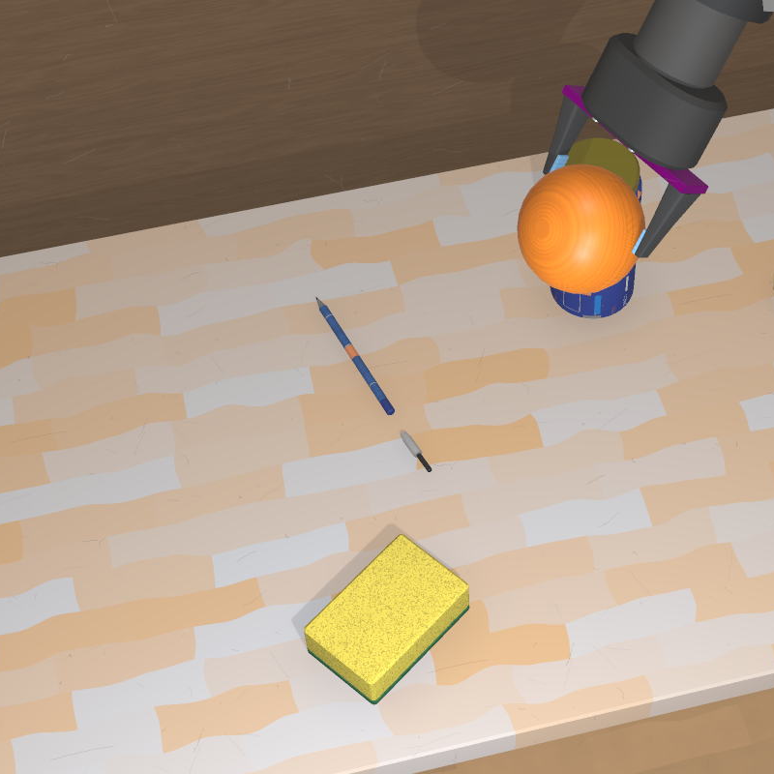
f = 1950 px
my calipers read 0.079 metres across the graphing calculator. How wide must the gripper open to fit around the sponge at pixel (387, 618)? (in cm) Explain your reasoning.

Distance from the camera ≈ 140.5 cm
Edges: (351, 581), (425, 654)
Size in the image = sqrt((425 - 351)^2 + (654 - 581)^2) = 104 px
Real size = distance from the camera * size in the image / focal length = 140.5 * 104 / 1950 = 7.5 cm
